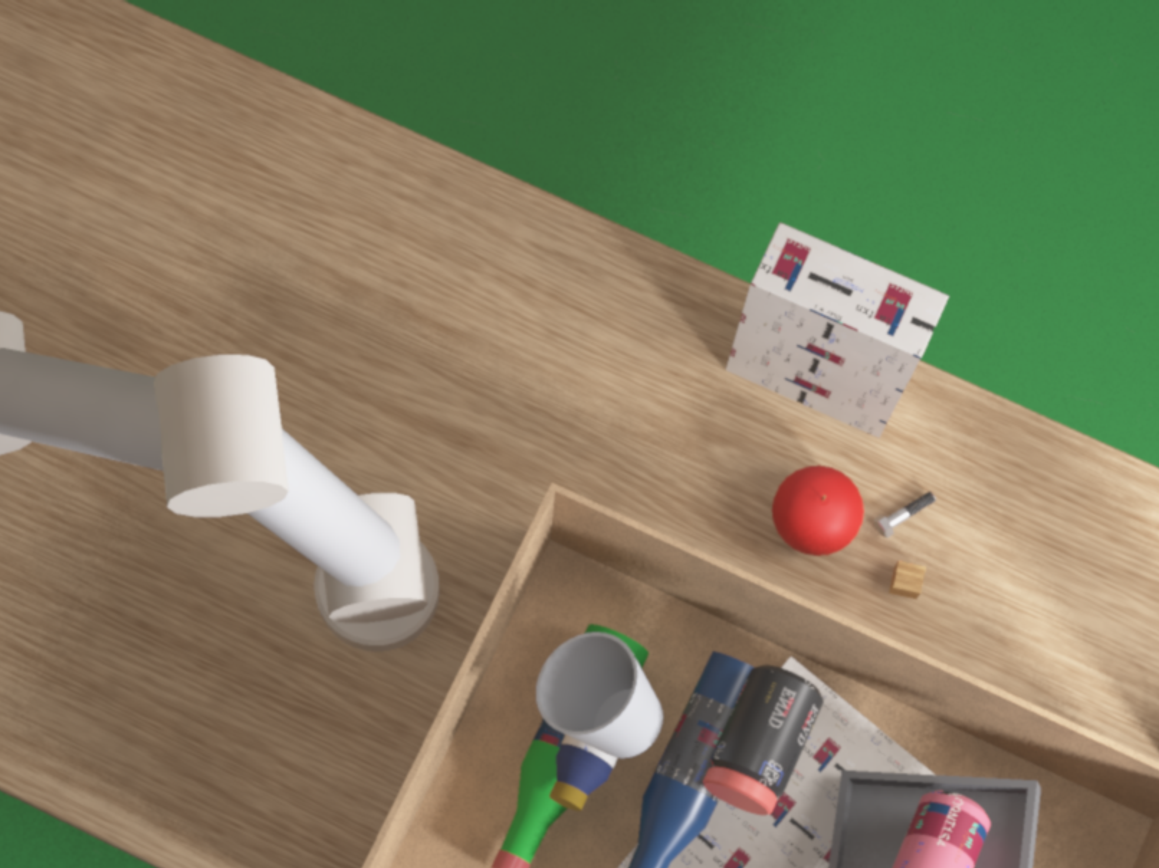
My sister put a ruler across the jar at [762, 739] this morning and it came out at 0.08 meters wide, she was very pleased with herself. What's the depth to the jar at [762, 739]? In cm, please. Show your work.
True span ≈ 8.0 cm (as stated)
Endpoints: (726, 722), (798, 755)
Span in pixels = sqrt((798 - 726)^2 + (755 - 722)^2) = 79 px
Focal length ≈ 2540 px
Depth = focal length * true span / span in pixels = 2540 * 8.0 / 79 = 257.2 cm
